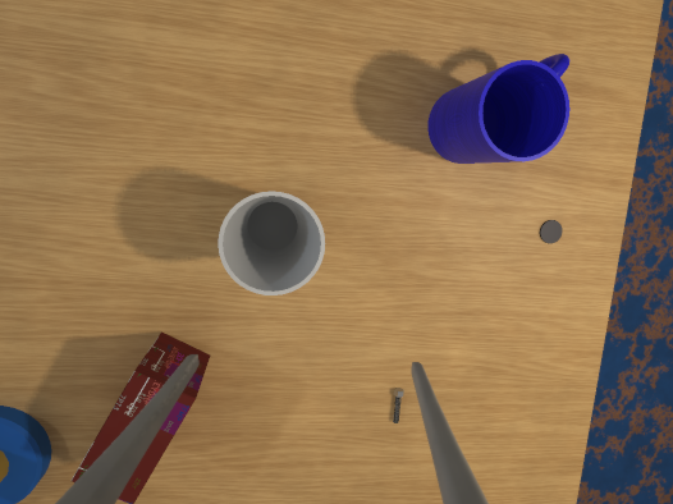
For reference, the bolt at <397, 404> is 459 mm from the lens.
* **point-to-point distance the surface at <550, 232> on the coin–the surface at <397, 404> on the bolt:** 232 mm.
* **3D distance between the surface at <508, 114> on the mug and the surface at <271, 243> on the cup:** 242 mm.
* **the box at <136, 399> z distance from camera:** 343 mm.
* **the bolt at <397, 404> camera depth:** 459 mm.
